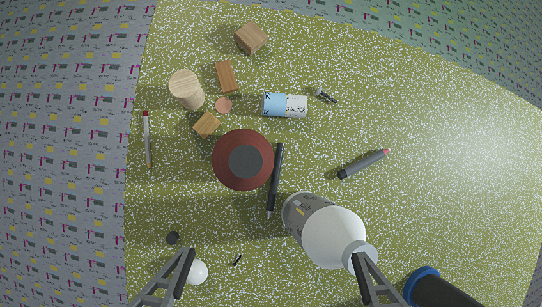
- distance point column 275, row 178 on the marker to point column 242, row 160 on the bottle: 15.3 cm
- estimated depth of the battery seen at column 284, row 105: 35.4 cm
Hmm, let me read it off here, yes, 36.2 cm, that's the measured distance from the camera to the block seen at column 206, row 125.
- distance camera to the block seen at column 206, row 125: 36.2 cm
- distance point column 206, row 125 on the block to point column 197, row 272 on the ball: 21.2 cm
